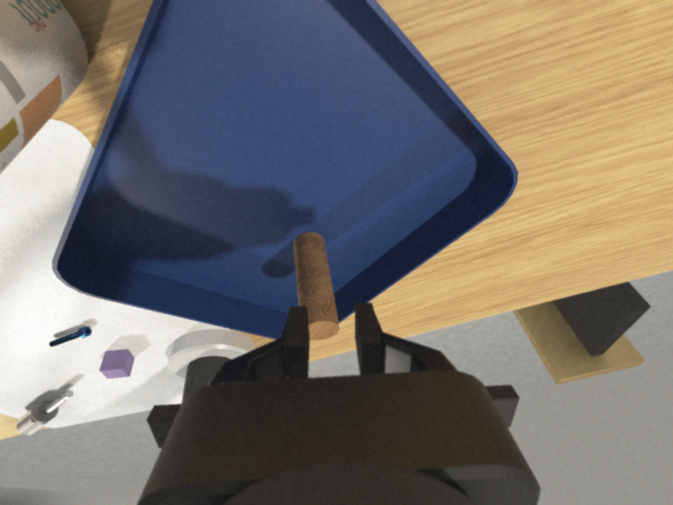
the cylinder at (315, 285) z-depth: 21.6 centimeters
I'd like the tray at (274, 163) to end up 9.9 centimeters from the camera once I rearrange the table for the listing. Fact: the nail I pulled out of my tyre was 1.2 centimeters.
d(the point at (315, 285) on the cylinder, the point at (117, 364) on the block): 25.2 centimeters
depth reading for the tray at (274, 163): 20 centimeters
